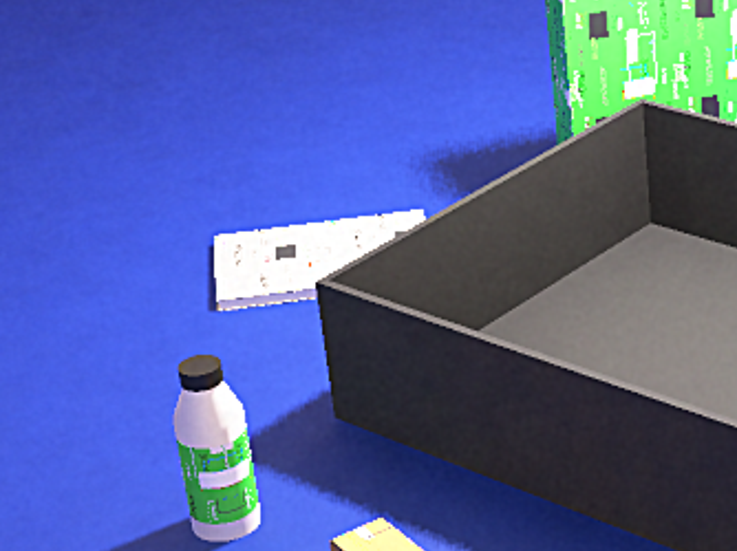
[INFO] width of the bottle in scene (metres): 0.05
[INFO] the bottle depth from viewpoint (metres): 1.63
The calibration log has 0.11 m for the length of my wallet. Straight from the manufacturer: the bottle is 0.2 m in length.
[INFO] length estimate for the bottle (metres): 0.2
